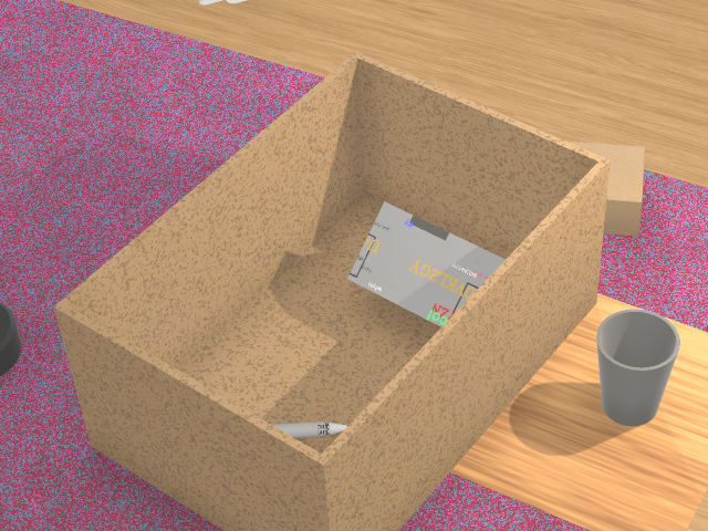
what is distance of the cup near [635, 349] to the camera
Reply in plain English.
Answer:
The z-distance from the camera to the cup near [635, 349] is 128 cm.
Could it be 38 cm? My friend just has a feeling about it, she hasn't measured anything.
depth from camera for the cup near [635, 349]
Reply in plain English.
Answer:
The distance from the camera to the cup near [635, 349] is 128 cm.
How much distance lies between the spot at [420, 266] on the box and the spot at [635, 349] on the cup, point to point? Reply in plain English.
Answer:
Measured point to point, the spot at [420, 266] on the box and the spot at [635, 349] on the cup are 19.3 cm apart.
